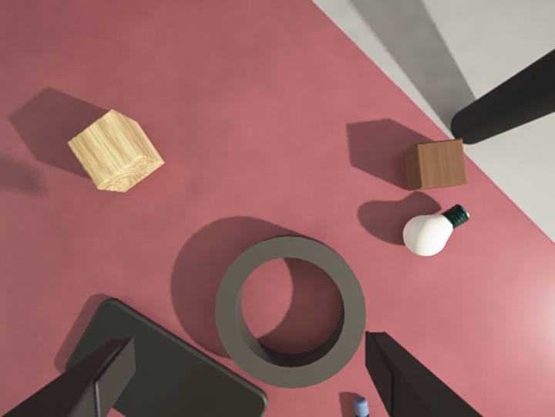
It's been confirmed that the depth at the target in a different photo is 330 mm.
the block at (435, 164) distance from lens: 236 mm.
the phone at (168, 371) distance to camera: 272 mm.
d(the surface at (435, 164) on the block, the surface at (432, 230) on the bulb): 43 mm.
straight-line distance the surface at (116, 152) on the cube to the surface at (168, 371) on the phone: 165 mm.
